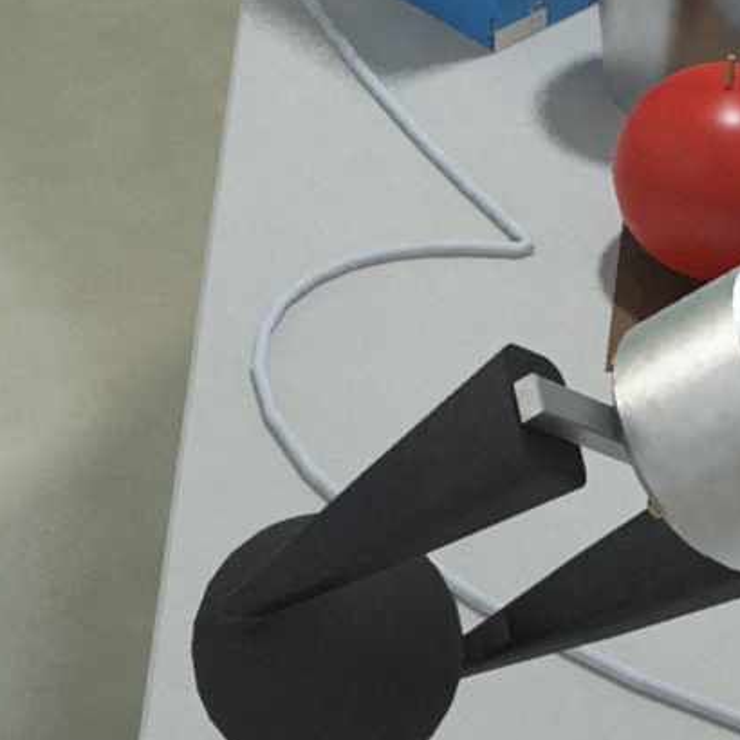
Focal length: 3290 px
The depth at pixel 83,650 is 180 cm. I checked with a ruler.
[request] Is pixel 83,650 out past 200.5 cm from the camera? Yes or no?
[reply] No.
